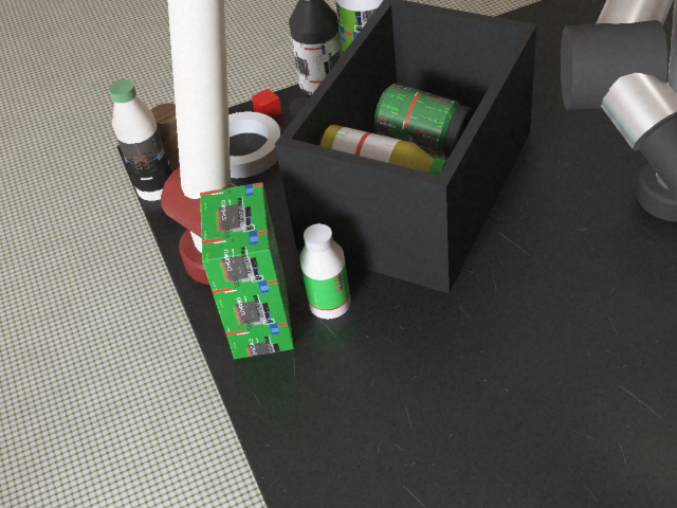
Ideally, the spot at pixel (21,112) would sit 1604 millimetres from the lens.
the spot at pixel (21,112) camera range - 2491 millimetres
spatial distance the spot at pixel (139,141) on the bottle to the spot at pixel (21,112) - 1498 millimetres
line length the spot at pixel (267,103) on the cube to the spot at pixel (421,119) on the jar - 279 millimetres
